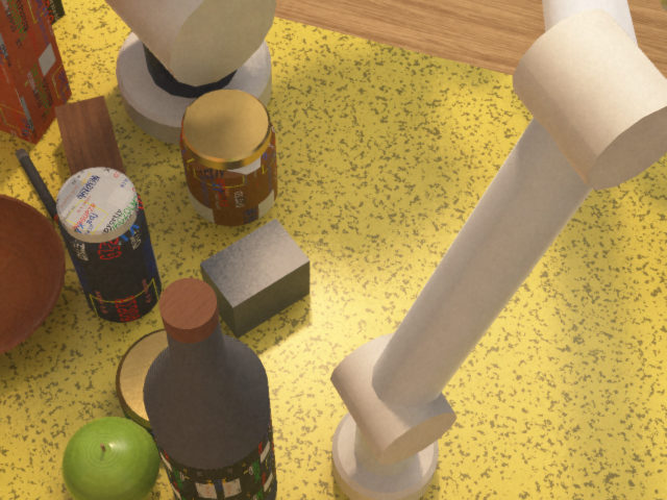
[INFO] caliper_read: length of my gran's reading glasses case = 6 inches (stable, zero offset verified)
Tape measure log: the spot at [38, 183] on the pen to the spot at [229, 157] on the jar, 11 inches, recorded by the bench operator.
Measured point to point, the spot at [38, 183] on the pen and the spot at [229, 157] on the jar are 11 inches apart.
